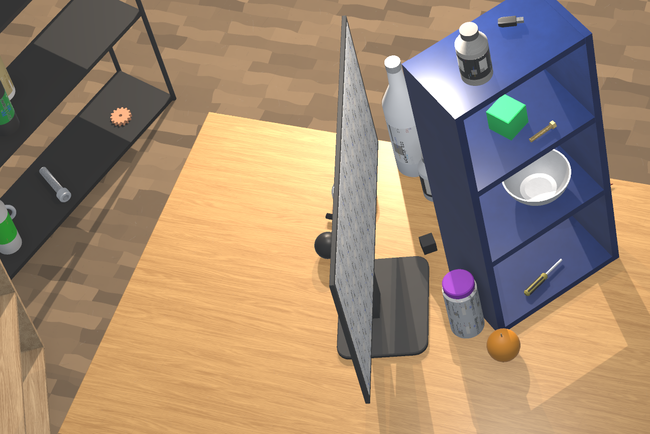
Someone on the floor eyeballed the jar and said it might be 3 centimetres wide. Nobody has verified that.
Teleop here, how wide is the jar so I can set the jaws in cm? 6
